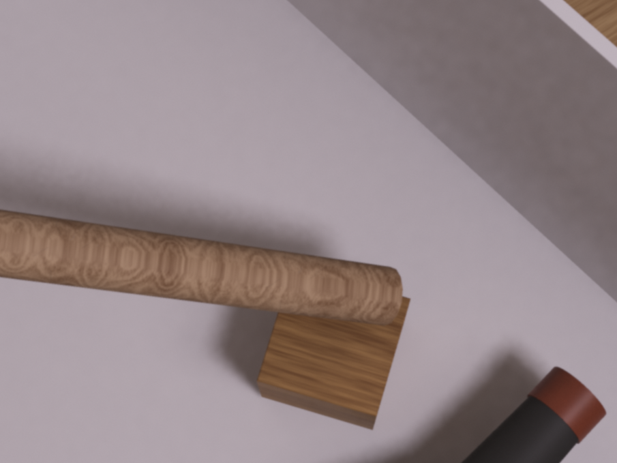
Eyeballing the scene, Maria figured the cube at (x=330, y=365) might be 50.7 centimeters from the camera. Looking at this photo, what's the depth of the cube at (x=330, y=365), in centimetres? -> 65.5
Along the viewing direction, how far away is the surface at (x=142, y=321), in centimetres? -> 71.4
